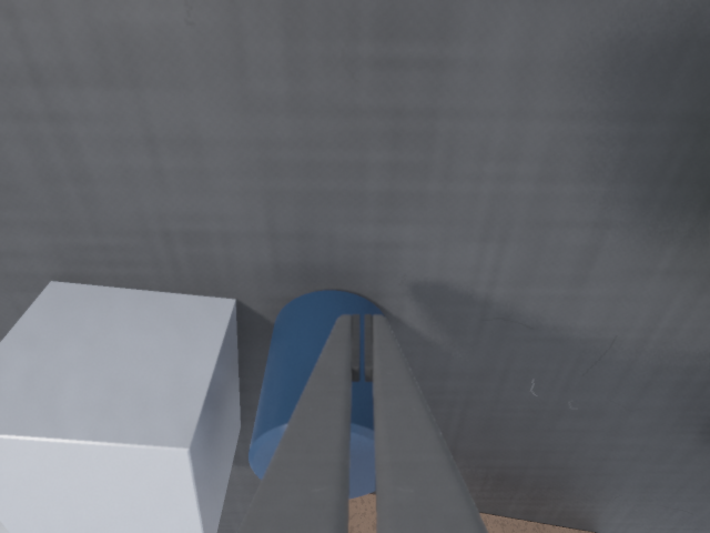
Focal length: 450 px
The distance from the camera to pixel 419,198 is 124 mm.
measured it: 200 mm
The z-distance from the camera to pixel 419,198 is 200 mm.
